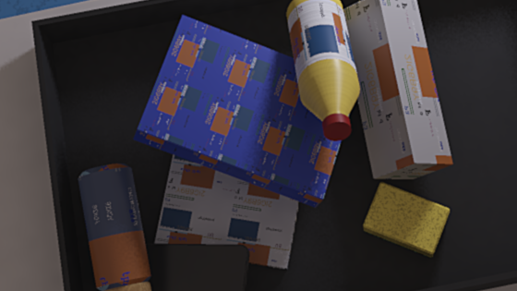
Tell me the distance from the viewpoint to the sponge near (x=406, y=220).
1.46 m
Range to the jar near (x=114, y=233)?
1.4 m
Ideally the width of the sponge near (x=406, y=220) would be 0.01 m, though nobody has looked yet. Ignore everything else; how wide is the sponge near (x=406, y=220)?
0.06 m
